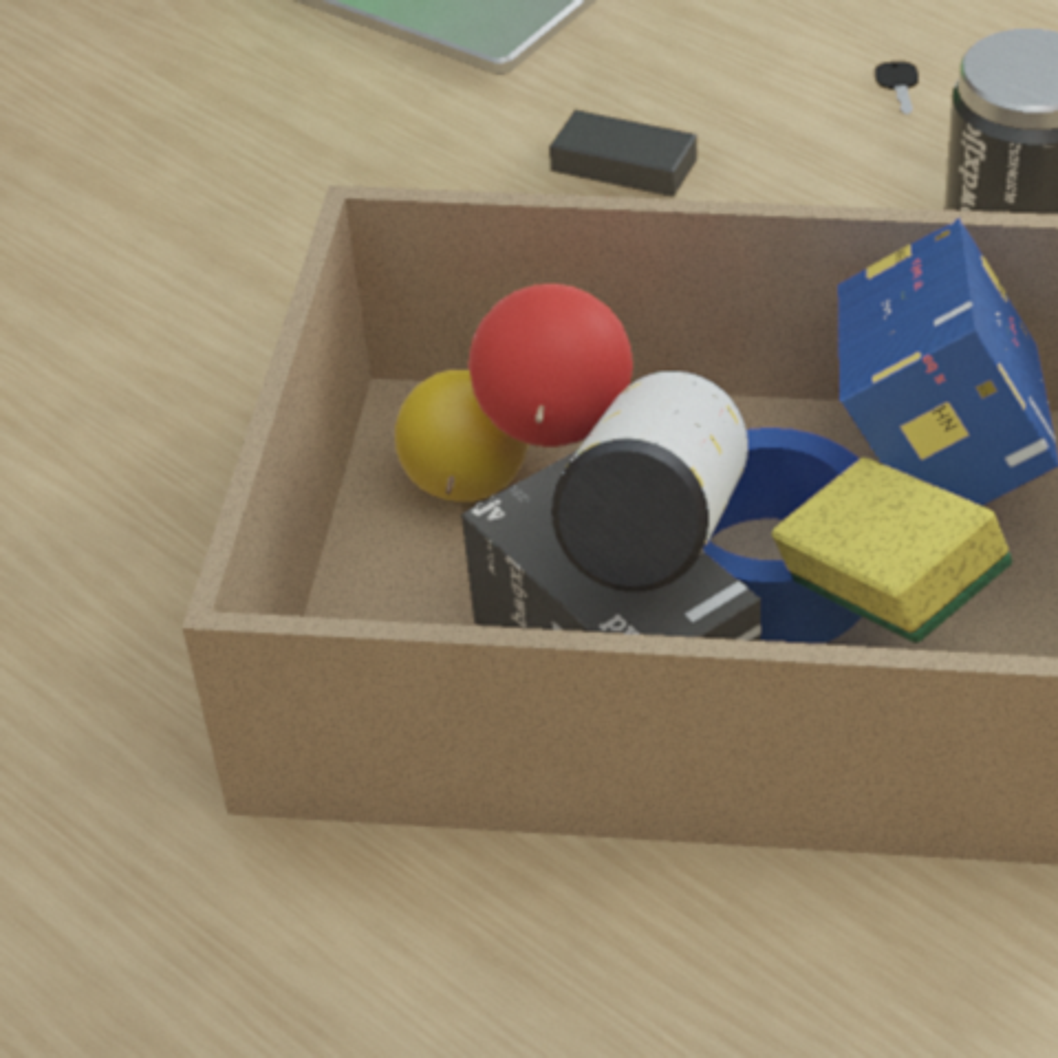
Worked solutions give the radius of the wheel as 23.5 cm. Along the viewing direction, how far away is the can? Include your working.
True size ≈ 6.2 cm
Endpoints: (582, 447), (718, 515)
Size in pixels = sqrt((718 - 582)^2 + (515 - 447)^2) = 152 px
Focal length ≈ 2420 px
Distance = focal length * true size / size in pixels = 2420 * 6.2 / 152 = 98.7 cm
